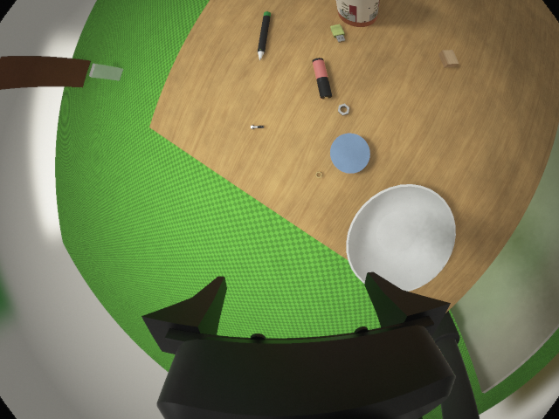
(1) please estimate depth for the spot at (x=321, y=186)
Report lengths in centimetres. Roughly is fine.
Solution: 32 cm
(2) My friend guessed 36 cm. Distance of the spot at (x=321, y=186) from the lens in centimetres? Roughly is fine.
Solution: 32 cm
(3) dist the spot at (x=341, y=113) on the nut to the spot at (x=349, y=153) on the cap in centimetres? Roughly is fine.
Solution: 6 cm
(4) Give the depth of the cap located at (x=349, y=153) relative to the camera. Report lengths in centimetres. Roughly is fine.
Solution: 28 cm
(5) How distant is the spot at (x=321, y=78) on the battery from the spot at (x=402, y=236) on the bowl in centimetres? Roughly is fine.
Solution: 28 cm
